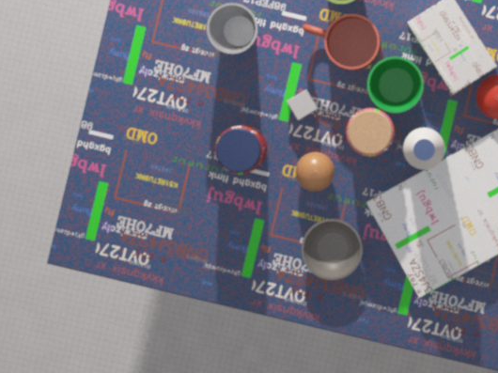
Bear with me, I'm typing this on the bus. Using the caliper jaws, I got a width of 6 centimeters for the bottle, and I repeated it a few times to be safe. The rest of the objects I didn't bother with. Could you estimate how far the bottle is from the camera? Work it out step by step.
True span = 6.0 cm, as given
Opposite edges: (403, 147), (443, 147)
Span in the image = 443 - 403 = 40 px
Focal length ~ 1960 px
Depth = focal length * true span / span in the image = 1960 * 6.0 / 40 = 294.0 cm
